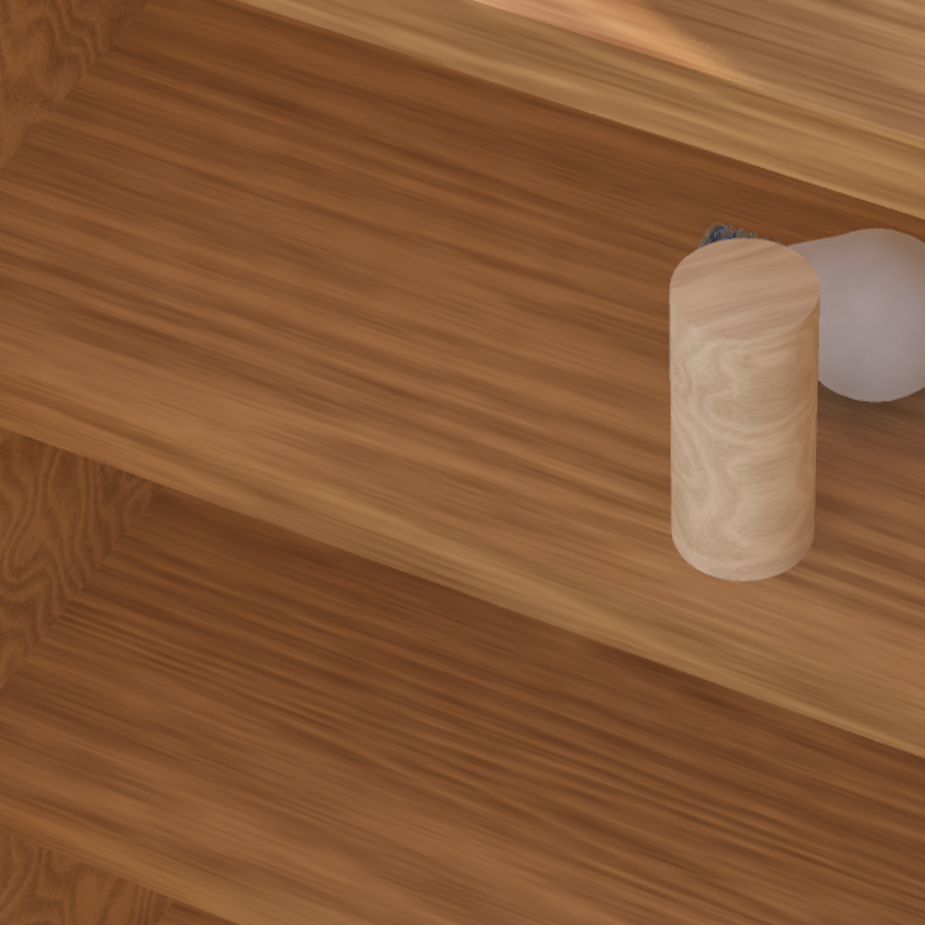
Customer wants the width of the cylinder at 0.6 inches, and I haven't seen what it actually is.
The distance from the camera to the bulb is 36.2 inches.
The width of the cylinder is 1.1 inches.
